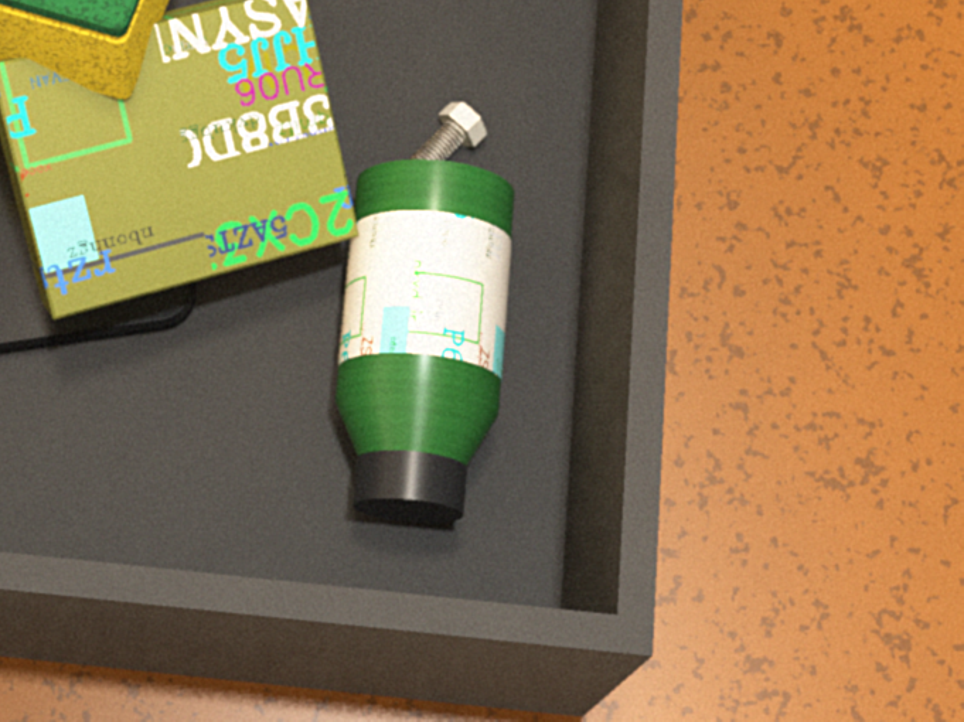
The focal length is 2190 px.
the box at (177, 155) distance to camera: 59 cm
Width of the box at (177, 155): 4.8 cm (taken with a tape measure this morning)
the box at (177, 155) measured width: 4.8 cm
